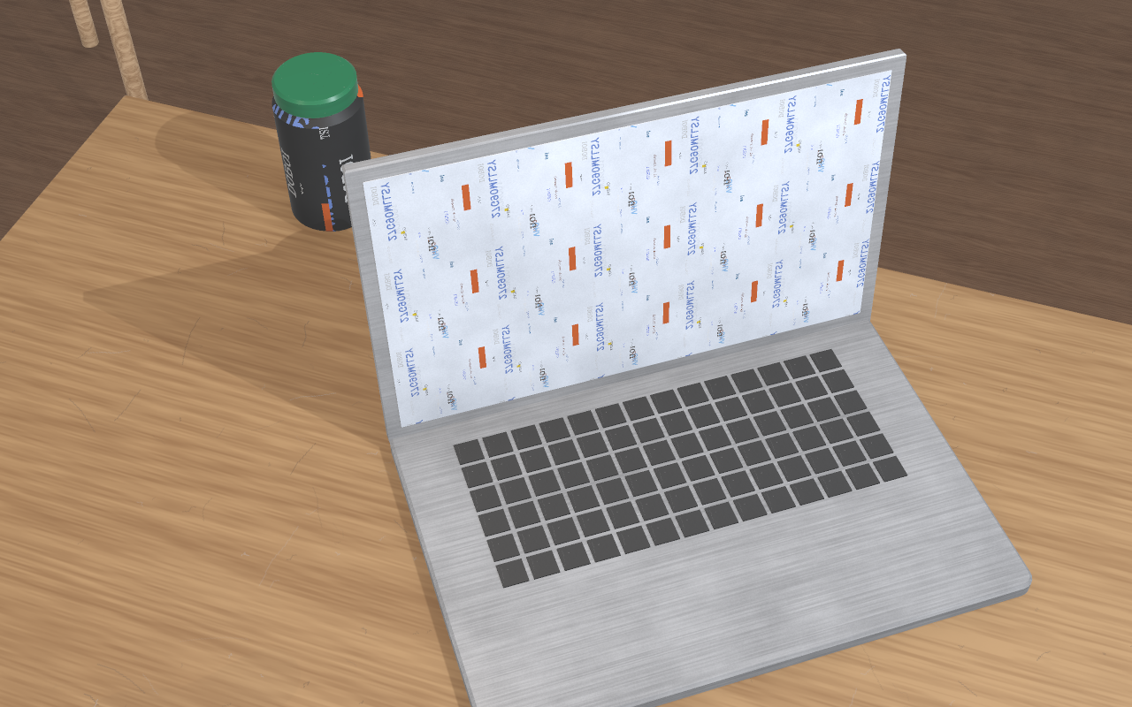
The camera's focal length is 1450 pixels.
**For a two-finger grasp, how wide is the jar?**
around 6.1 cm

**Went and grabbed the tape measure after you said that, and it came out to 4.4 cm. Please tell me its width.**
4.4 cm

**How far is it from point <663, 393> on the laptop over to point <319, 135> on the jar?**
around 21.4 cm

